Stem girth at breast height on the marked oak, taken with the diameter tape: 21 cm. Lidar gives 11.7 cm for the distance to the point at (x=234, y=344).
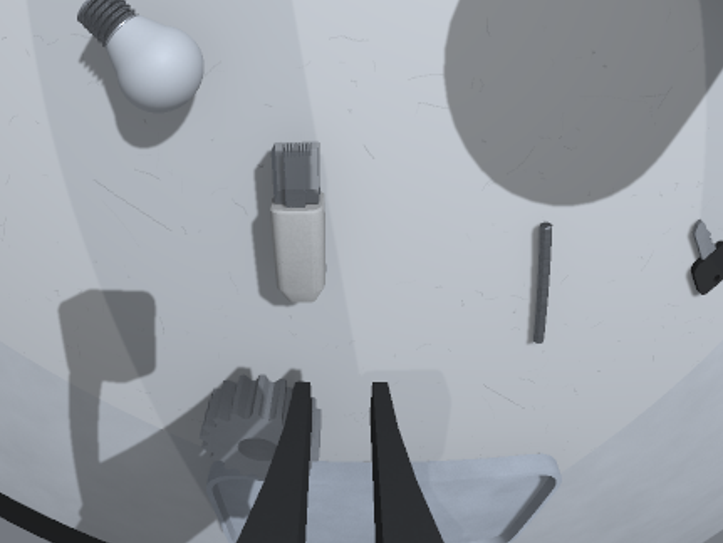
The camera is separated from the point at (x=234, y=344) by 11.7 cm.
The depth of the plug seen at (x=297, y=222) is 8.4 cm.
